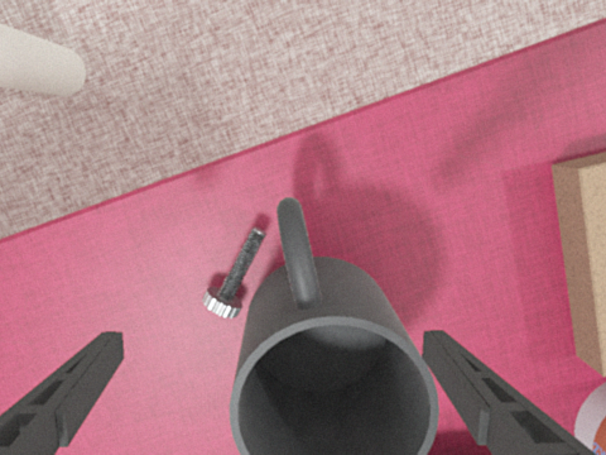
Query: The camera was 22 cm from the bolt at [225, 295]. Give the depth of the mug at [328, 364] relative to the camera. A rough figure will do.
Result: ~24 cm
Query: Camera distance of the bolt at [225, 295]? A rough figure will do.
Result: 22 cm
